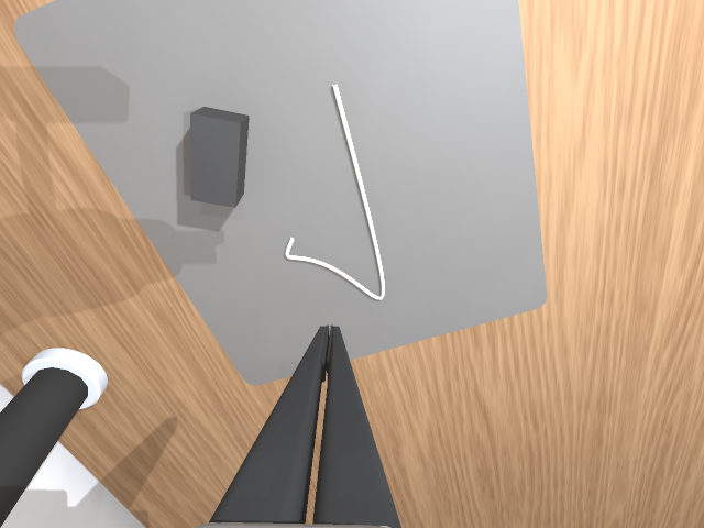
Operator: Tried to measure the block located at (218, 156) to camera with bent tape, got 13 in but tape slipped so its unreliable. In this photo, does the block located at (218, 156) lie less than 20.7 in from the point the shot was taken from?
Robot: yes
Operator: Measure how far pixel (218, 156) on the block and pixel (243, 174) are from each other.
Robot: 1.5 in
